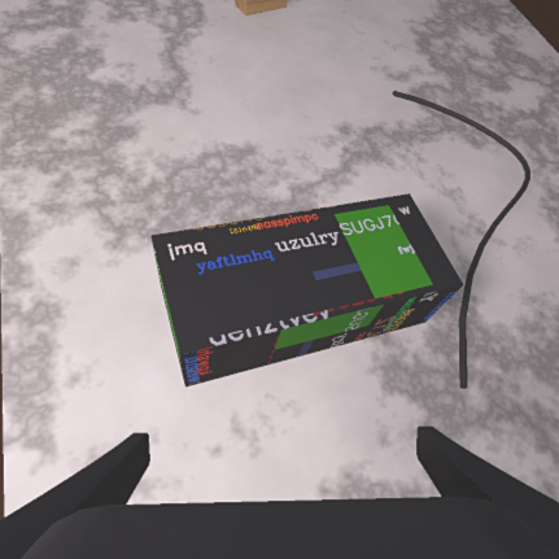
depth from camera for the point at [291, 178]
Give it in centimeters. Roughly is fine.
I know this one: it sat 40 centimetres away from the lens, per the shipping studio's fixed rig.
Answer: 40
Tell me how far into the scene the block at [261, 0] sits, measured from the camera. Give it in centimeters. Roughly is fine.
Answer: 53
